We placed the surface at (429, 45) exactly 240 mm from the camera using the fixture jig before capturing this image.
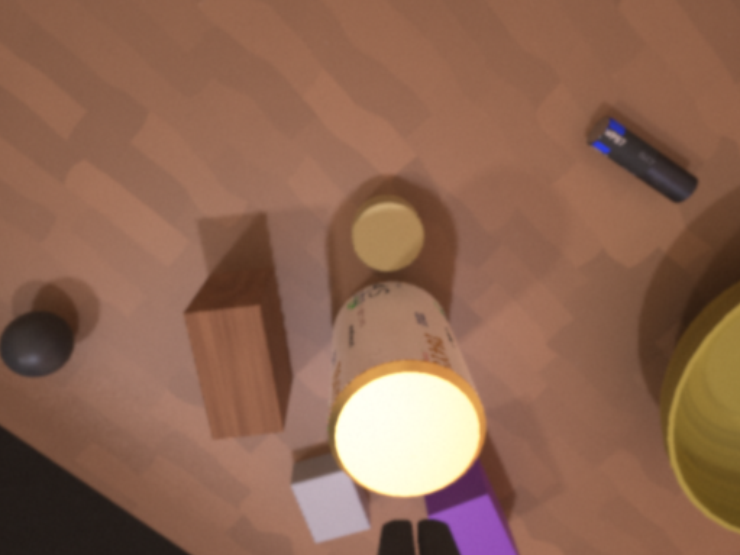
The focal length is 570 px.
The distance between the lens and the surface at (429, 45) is 240 mm.
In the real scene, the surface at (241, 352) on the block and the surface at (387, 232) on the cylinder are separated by 81 mm, point to point.
